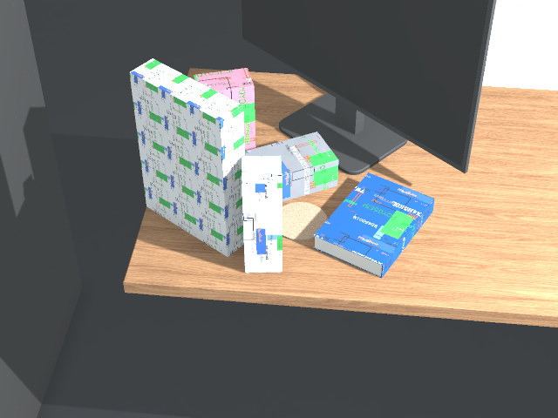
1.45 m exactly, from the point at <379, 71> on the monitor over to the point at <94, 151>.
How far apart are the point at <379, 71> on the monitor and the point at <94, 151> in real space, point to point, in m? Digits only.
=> 1.45
